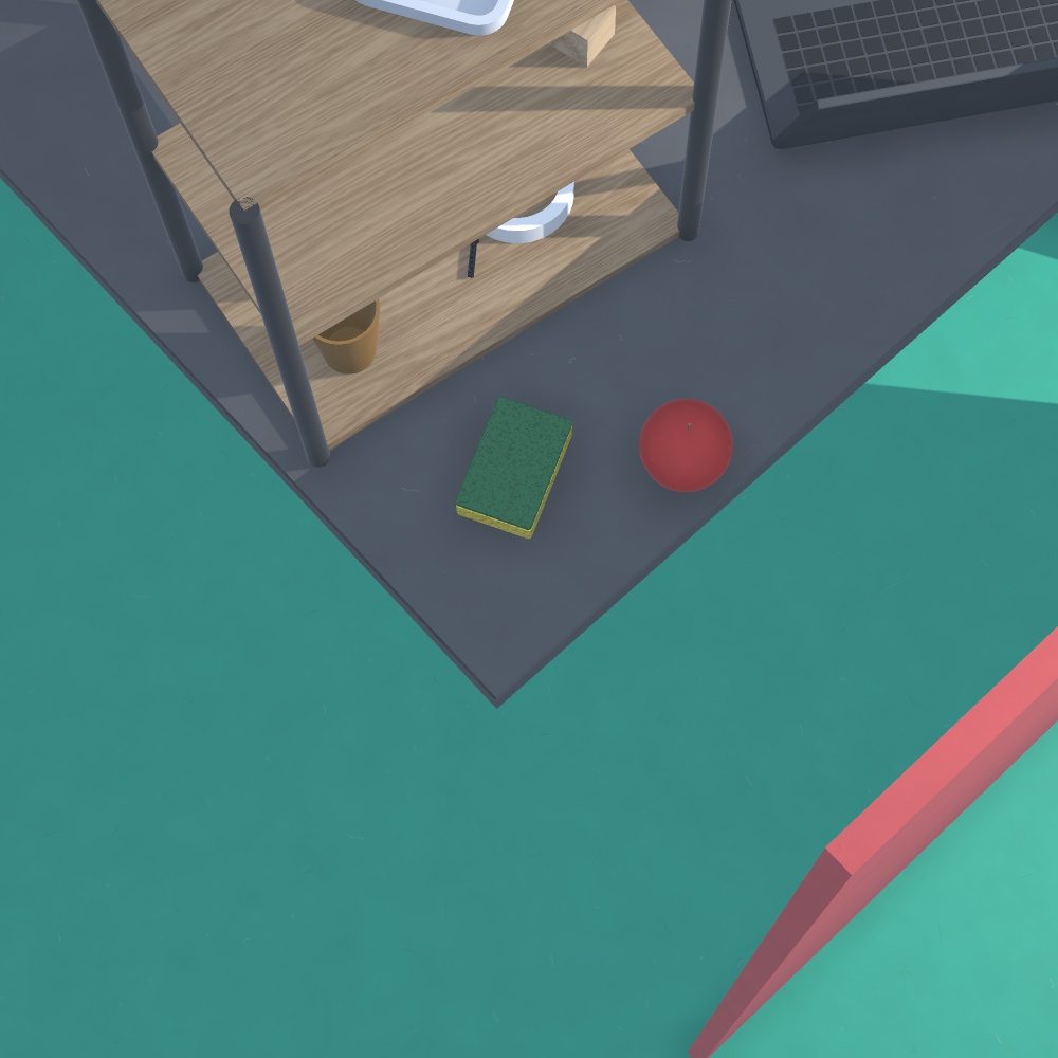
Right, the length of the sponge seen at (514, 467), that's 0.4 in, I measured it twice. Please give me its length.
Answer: 0.4 in can't be right. It looks like about 0.4ft.
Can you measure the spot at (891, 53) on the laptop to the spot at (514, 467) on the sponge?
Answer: 1.8ft
